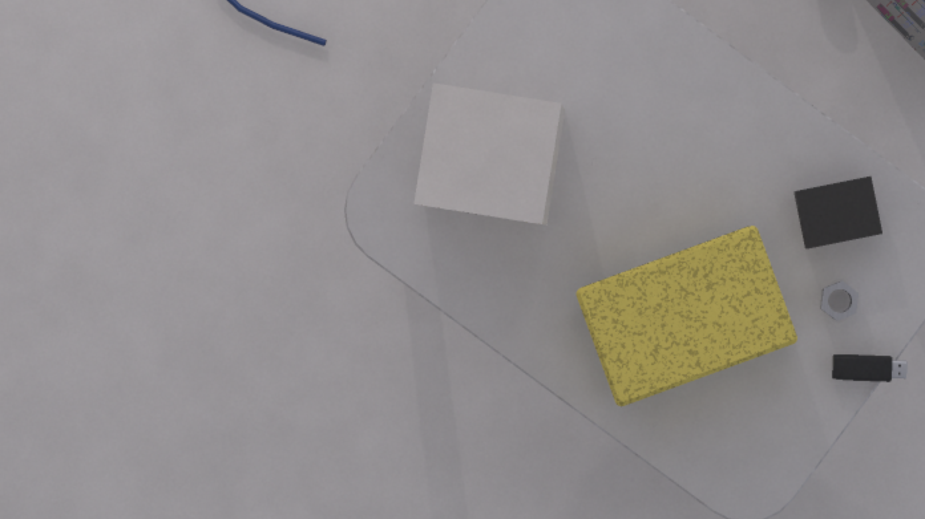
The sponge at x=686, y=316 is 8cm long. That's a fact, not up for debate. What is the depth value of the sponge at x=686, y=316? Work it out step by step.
Real size ≈ 8.0 cm (your figure)
Edge pixels: (597, 348), (776, 282)
Apparent size = √((776 - 597)² + (348 - 282)²) = 191 px
Focal length ≈ 2330 px
Distance from the camera = focal length · real size / apparent size = 2330 · 8.0 / 191 = 97.6 cm
